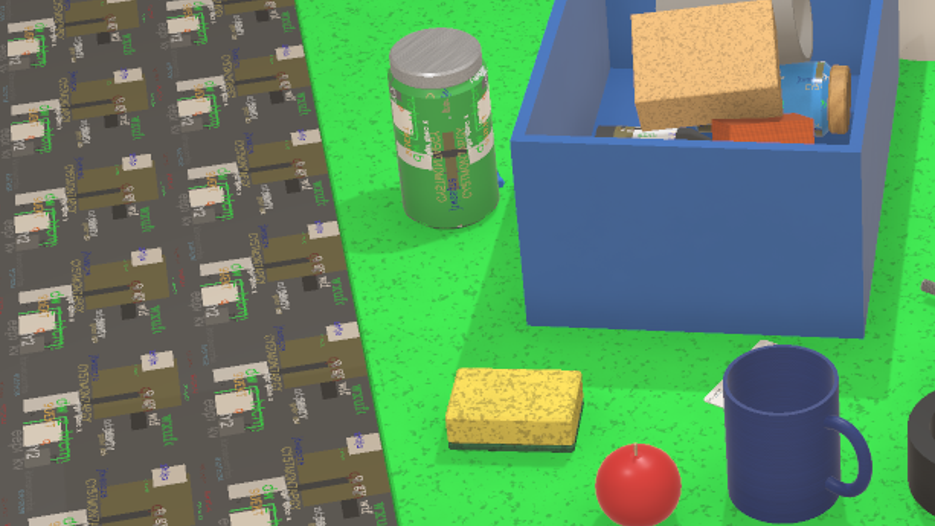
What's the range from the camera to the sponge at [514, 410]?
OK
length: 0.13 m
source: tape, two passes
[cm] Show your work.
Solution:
True size = 13.0 cm (your figure)
Edge pixels: (447, 408), (581, 411)
Apparent size = sqrt((581 - 447)**2 + (411 - 408)**2) = 134 px
Focal length ~ 3060 px
Distance from the camera = focal length * true size / apparent size = 3060 * 13.0 / 134 = 296.9 cm
